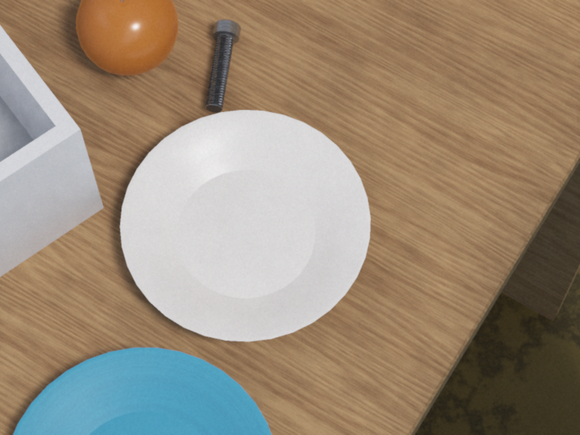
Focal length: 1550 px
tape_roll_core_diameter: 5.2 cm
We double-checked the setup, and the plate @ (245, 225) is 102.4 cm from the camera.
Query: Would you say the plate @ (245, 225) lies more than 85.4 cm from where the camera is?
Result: Yes
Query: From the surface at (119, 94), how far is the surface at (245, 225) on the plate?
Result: 13.3 cm
